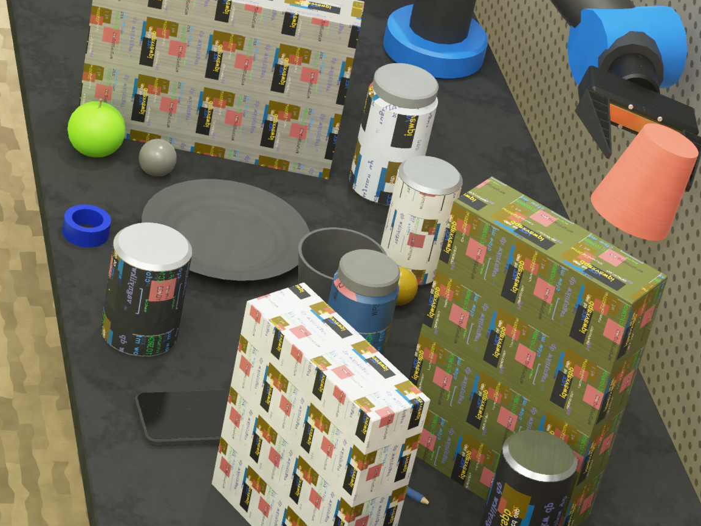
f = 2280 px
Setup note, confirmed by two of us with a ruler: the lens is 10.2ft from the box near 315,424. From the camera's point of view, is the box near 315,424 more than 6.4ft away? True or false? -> true
